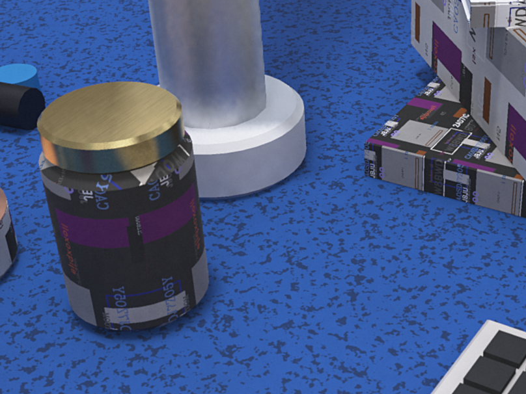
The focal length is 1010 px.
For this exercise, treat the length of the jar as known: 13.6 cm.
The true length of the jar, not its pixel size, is 13.6 cm.
